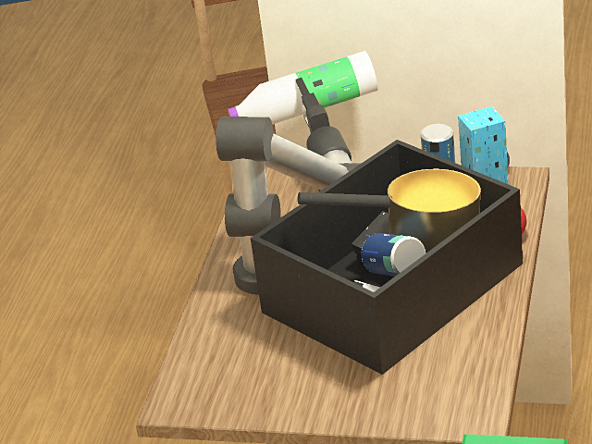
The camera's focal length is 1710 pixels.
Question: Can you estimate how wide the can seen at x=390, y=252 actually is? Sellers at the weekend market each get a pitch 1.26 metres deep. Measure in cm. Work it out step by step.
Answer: Depth ≈ 302.0 cm
Edge pixels: (390, 274), (395, 235)
Span in pixels = √((395 - 390)² + (274 - 235)²) = 39 px
Real span = depth · span in pixels / focal length = 302.0 · 39 / 1710 = 6.9 cm
